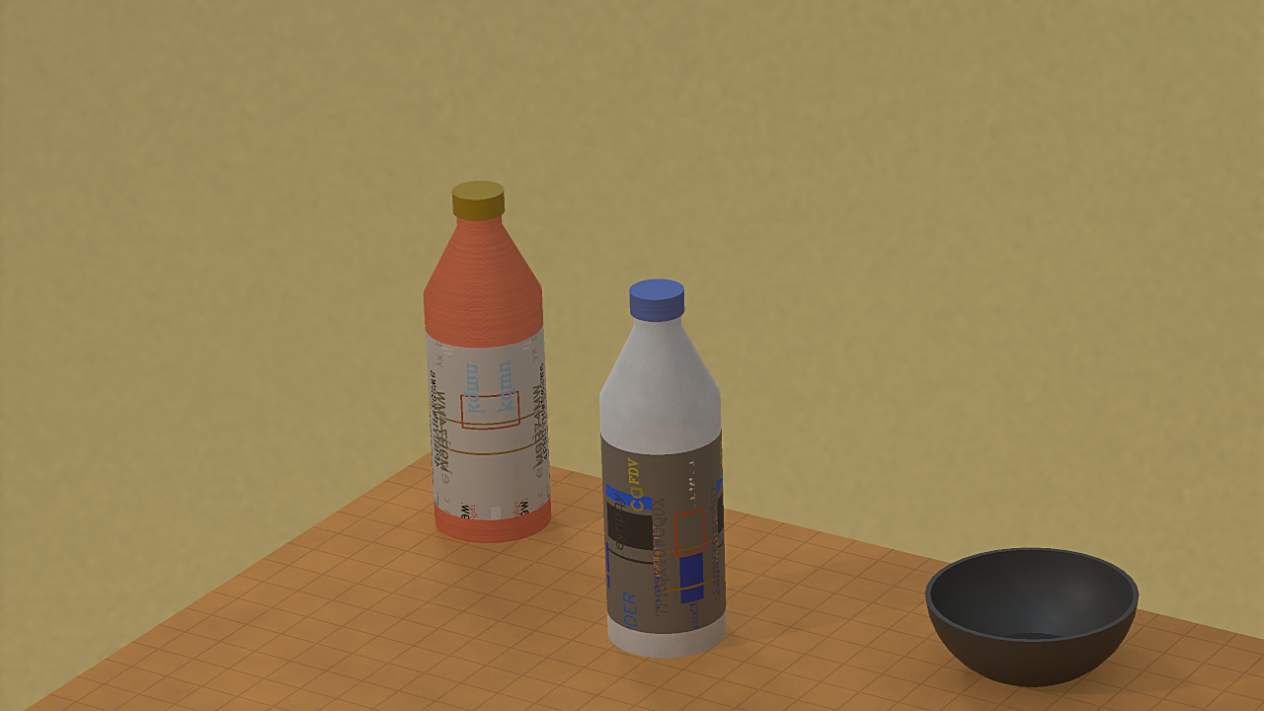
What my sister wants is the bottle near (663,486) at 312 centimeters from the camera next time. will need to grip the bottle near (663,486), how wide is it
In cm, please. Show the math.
Distance ≈ 274.8 cm
Opposite edges: (601, 470), (722, 466)
Size in pixels = √((722 - 601)² + (470 - 466)²) = 121 px
Focal length ≈ 4990 px
Real size = distance × size in pixels / focal length = 274.8 × 121 / 4990 = 6.7 cm
